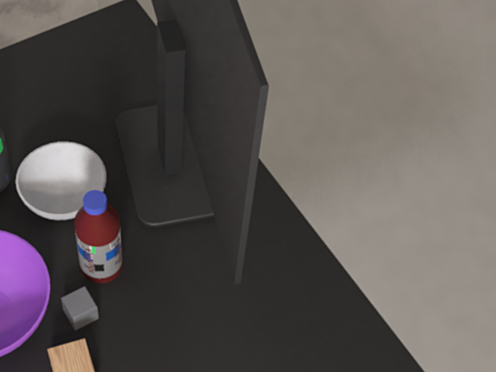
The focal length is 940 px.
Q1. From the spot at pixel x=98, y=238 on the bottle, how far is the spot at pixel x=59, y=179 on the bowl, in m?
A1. Around 0.22 m.

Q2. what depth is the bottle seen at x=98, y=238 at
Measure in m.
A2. Around 1.21 m.

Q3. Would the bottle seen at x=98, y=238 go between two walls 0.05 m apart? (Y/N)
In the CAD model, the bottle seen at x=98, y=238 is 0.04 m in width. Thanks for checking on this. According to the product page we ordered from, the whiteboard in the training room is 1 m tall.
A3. Y.

